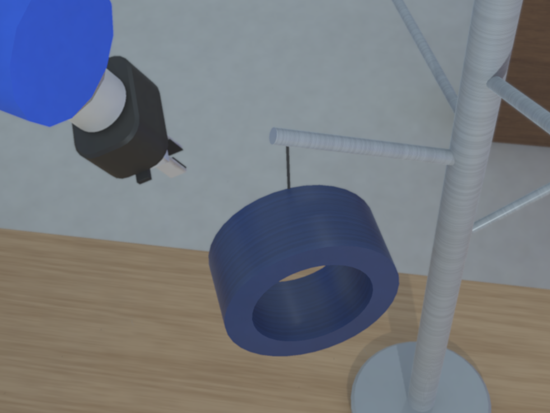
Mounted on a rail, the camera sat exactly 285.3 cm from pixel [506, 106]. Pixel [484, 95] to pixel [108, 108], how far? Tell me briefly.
It comes to 39.8 cm.

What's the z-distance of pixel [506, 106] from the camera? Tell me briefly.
That's 285.3 cm.

